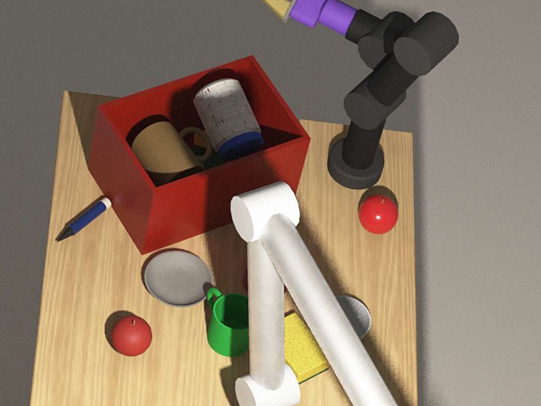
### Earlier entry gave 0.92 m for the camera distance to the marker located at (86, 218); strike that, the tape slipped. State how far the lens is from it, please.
3.88 m

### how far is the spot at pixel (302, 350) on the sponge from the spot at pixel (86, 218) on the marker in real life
0.44 m

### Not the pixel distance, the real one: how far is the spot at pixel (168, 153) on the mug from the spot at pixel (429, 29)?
0.48 m

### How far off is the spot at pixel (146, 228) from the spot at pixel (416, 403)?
0.53 m

